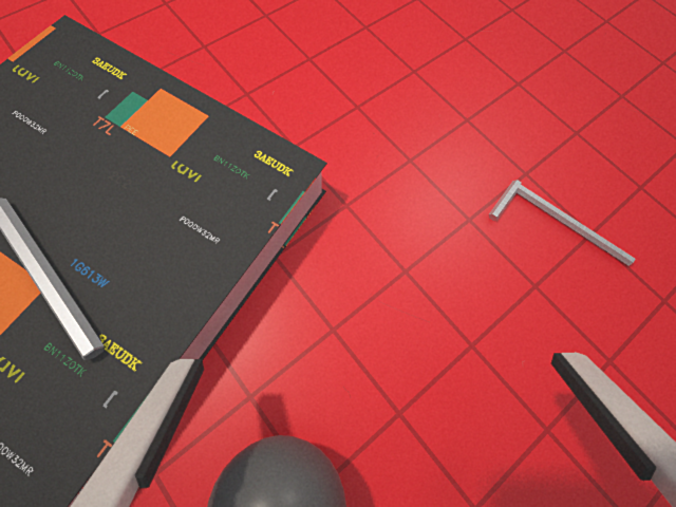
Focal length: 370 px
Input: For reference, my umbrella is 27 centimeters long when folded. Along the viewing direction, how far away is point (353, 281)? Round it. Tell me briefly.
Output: 16 centimeters, roughly.
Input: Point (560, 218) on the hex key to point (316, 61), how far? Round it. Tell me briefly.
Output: Approximately 15 centimeters.
